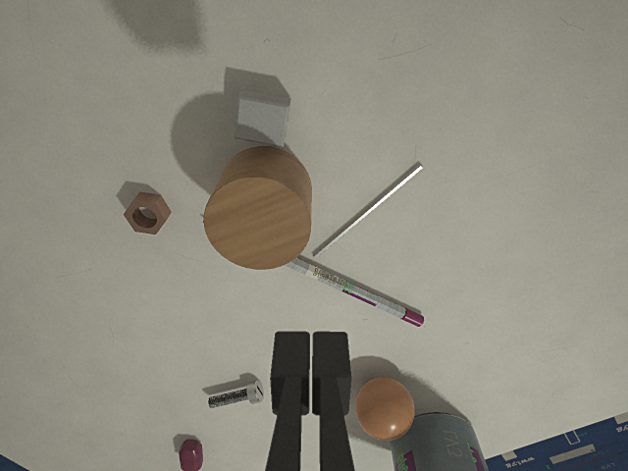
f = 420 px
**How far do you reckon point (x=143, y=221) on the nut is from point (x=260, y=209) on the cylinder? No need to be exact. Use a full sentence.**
From point (x=143, y=221) on the nut to point (x=260, y=209) on the cylinder it is 8 cm.

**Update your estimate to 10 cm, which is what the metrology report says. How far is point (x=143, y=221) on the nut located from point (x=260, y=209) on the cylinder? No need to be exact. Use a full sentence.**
Taking depth into account, point (x=143, y=221) on the nut and point (x=260, y=209) on the cylinder are 10 cm apart.

